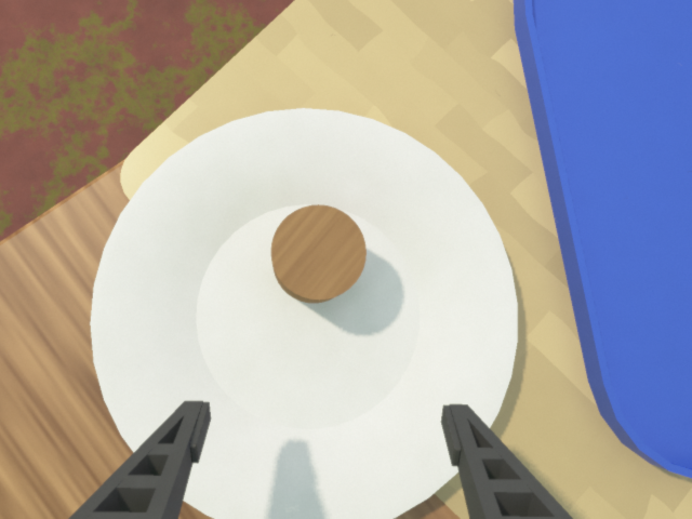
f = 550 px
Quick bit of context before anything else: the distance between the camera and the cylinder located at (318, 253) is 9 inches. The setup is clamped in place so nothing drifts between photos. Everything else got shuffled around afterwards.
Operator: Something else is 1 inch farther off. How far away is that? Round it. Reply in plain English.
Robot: It works out to 10 inches.
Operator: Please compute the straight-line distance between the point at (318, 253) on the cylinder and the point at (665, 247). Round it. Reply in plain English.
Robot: I get 7 inches.
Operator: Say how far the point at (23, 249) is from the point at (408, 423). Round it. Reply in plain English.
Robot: 8 inches
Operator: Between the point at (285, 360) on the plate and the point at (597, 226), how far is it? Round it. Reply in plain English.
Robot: Straight line: 7 inches.
